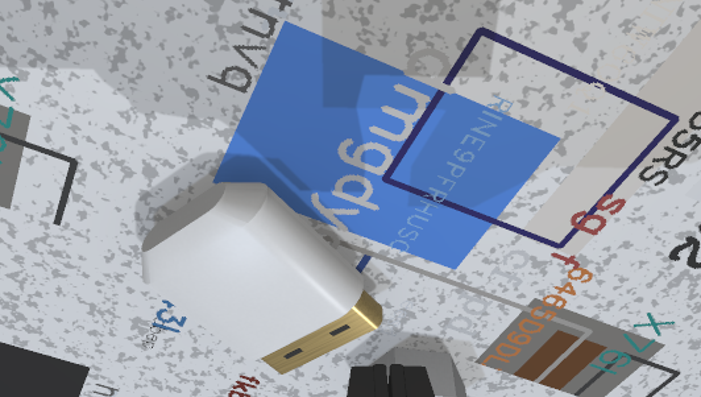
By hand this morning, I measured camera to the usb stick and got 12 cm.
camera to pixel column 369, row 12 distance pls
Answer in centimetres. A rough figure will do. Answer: Around 12 cm.
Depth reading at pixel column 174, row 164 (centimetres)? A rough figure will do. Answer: 14 cm or so.
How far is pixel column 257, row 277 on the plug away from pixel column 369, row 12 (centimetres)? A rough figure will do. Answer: 6 cm or so.
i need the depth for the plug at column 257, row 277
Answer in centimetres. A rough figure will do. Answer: The camera is 14 cm from the plug at column 257, row 277.
